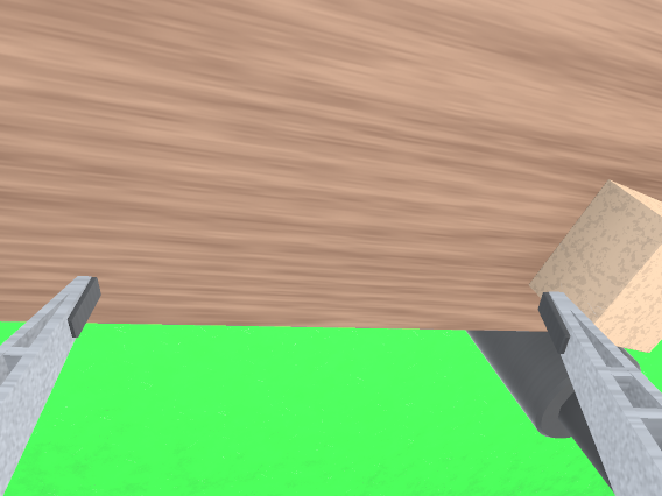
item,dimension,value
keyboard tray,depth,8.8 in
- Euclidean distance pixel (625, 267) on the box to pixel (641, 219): 1.1 in
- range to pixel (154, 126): 9.2 in
